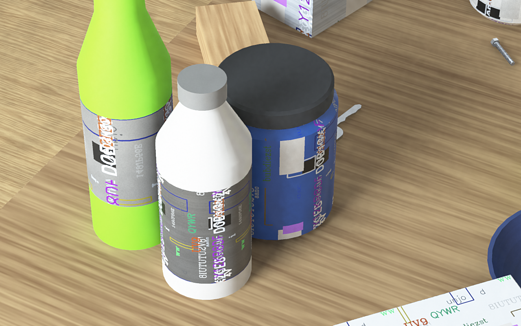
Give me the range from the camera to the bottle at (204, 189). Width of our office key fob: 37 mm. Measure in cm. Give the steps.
Physical span ≈ 5.9 cm
Endpoints: (157, 181), (251, 181)
Span in pixels = 251 − 157 = 94 px
Focal length ≈ 1340 px
Depth = focal length × physical span ÷ span in pixels = 1340 × 5.9 ÷ 94 = 84.1 cm
